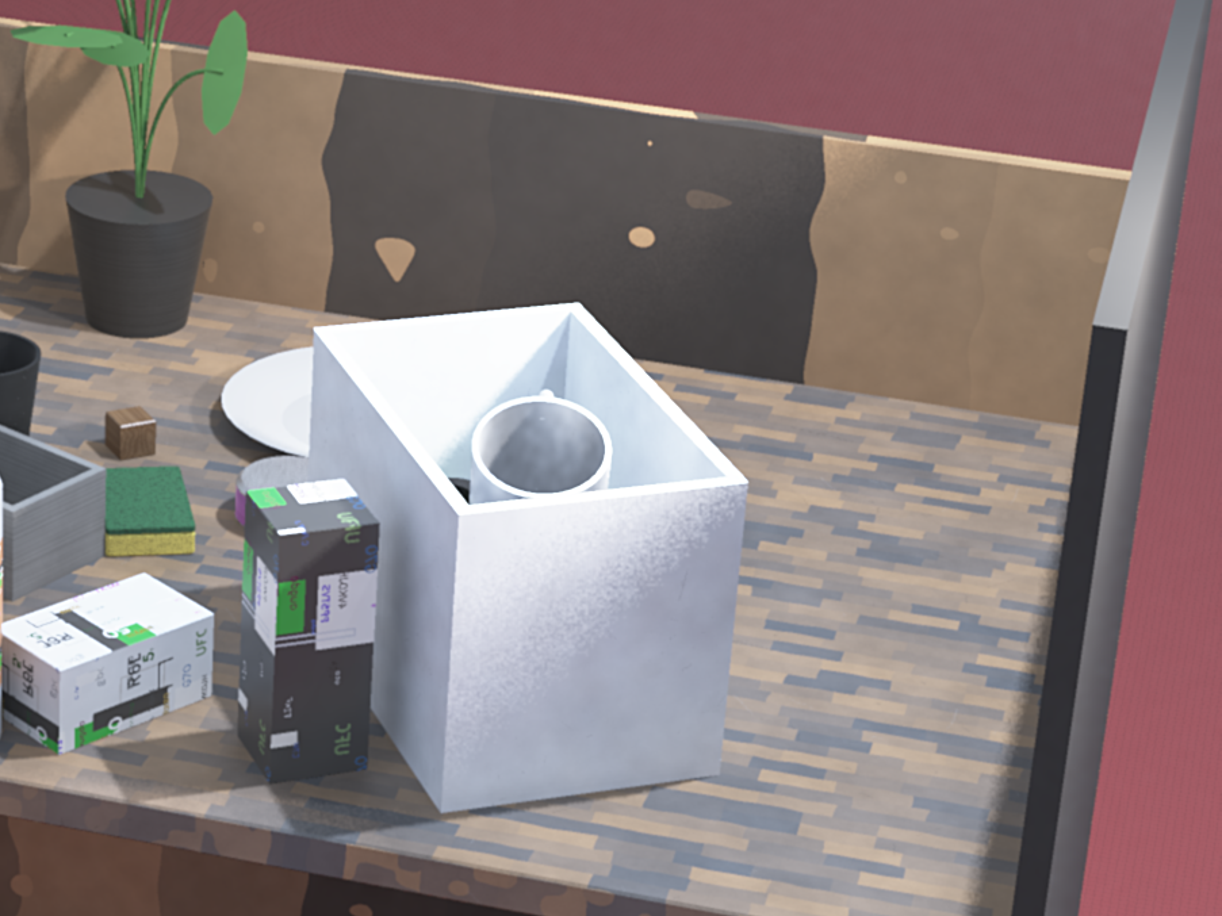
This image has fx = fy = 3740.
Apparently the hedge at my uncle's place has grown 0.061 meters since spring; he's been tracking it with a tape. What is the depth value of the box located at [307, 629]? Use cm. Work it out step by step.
Real span ≈ 9.1 cm
Opposite edges: (240, 629), (374, 634)
Apparent span = sqrt((374 - 240)^2 + (634 - 629)^2) = 134 px
Depth = focal length * real span / apparent span = 3740 * 9.1 / 134 = 254.0 cm
